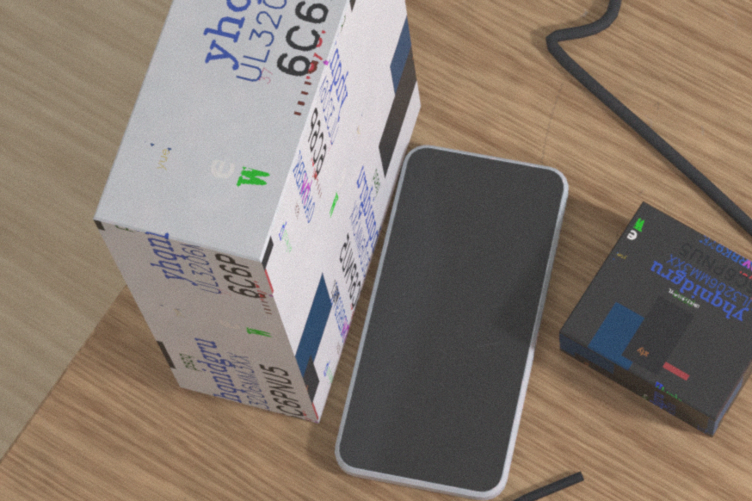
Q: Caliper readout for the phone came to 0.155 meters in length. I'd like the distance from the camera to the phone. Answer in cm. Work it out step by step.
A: Real size: about 15.5 cm (your figure)
Edge pixels: (415, 487), (487, 156)
Apparent size = sqrt((487 - 415)^2 + (487 - 156)^2) = 339 px
Focal length: about 2370 px
Distance = focal length * real size / apparent size = 2370 * 15.5 / 339 = 108.4 cm
